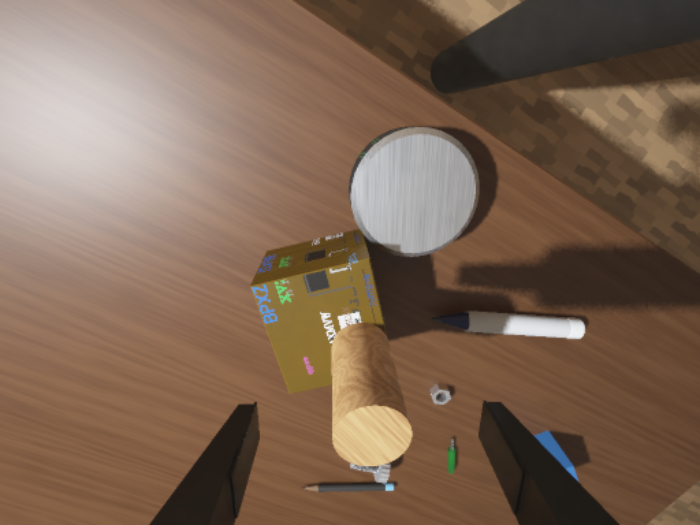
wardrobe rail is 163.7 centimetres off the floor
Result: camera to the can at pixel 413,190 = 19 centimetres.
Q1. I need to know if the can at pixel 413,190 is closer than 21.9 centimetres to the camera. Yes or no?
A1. yes

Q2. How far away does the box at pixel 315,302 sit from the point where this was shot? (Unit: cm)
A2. 18.3

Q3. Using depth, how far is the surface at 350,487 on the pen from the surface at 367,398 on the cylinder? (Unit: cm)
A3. 20.9

